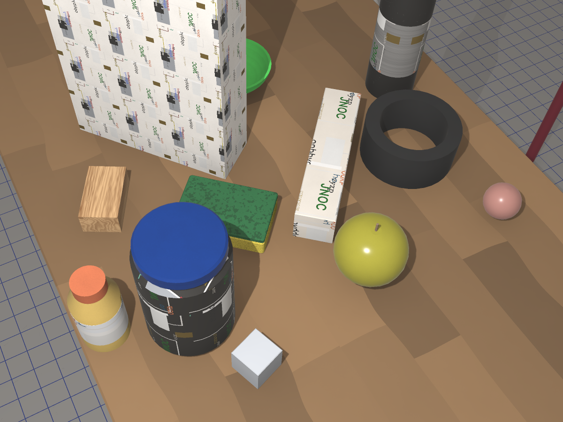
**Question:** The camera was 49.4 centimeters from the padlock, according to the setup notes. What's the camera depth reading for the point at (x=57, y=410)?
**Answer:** 142.6 centimeters

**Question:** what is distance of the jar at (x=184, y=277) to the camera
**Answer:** 52.7 centimeters

